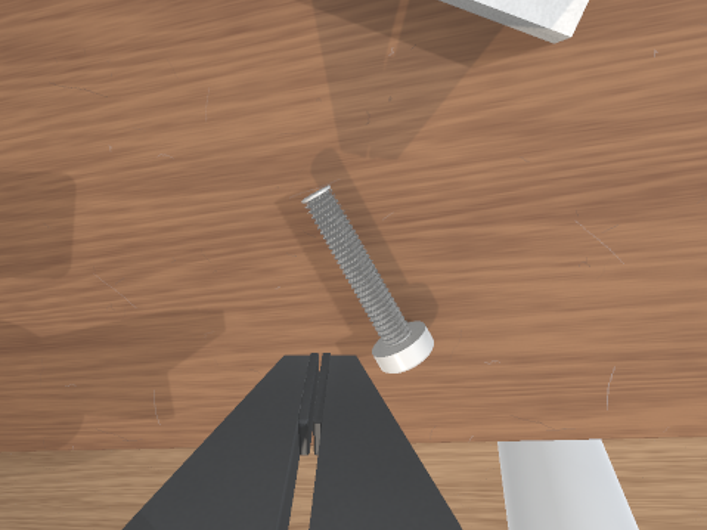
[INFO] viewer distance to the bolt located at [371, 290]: 15.1 cm.
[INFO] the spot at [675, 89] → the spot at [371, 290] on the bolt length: 9.8 cm.
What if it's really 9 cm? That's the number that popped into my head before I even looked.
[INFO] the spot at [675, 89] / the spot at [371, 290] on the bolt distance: 9.8 cm.
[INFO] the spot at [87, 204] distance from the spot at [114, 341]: 5.3 cm.
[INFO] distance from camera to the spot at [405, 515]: 7.2 cm.
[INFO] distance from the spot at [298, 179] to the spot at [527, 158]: 6.9 cm.
